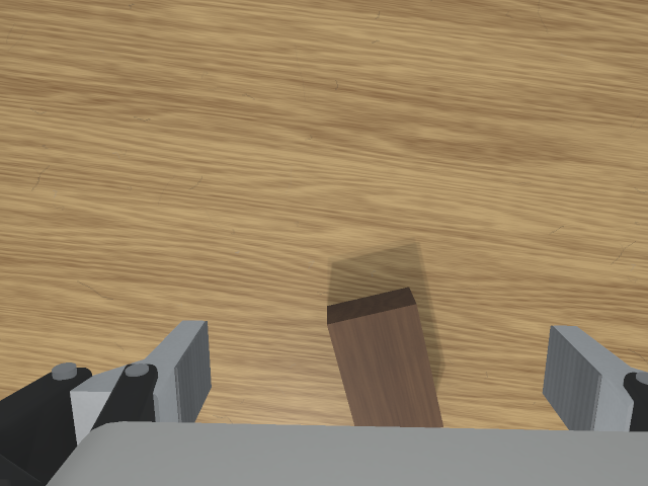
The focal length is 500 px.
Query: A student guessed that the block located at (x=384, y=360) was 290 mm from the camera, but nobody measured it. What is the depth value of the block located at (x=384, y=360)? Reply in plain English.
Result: Somewhere near 246 mm.
